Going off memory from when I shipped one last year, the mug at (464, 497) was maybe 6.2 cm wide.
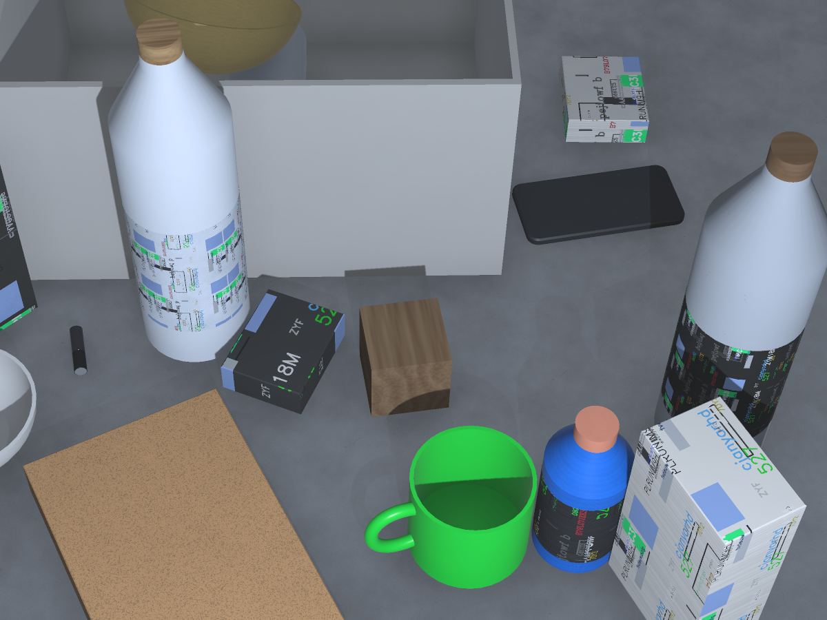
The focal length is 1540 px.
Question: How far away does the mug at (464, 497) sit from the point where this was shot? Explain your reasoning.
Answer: Physical span ≈ 9.4 cm
Endpoints: (409, 478), (528, 534)
Span in the image = √((528 - 409)² + (534 - 478)²) = 132 px
Depth = focal length × physical span / span in the image = 1540 × 9.4 / 132 = 109.7 cm
